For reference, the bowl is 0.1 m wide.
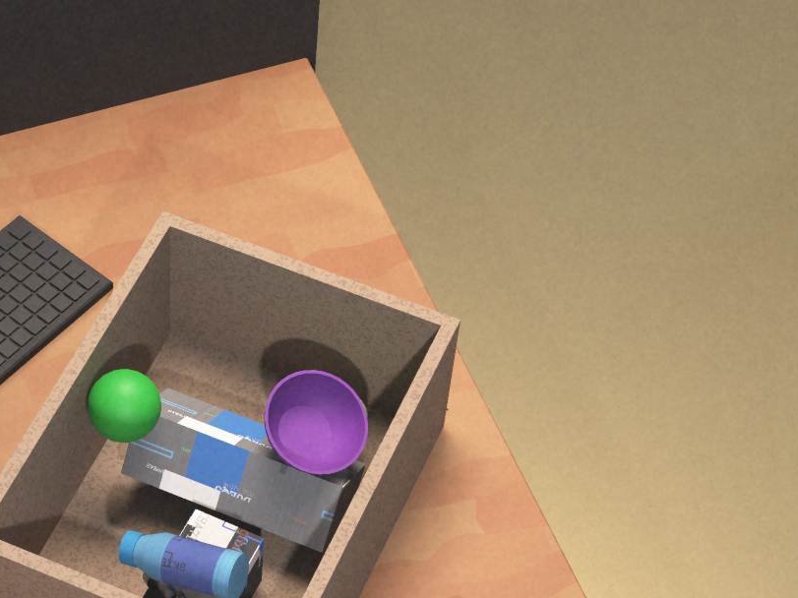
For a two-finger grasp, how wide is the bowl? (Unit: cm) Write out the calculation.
Physical span = 10.0 cm (as stated)
So the width is 10.0 cm.
